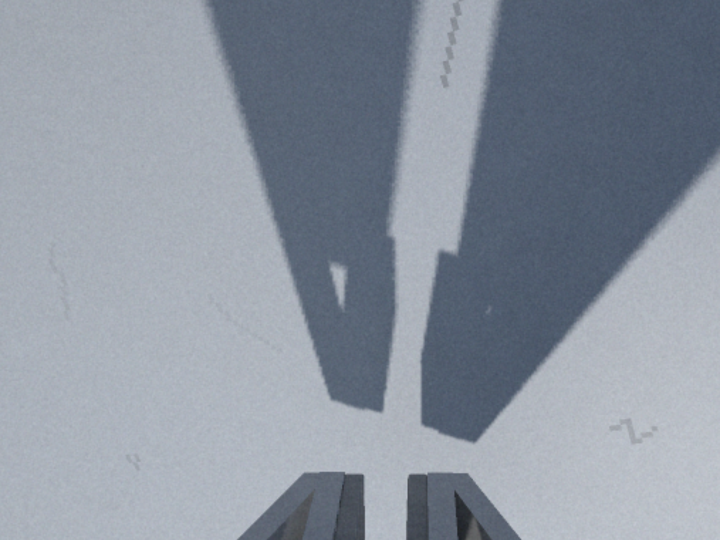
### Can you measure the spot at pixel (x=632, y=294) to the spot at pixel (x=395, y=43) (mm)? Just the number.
38

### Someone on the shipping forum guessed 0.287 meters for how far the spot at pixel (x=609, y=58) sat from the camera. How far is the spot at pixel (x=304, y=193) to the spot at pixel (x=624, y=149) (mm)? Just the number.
37

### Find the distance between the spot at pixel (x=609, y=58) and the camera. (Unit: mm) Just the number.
98

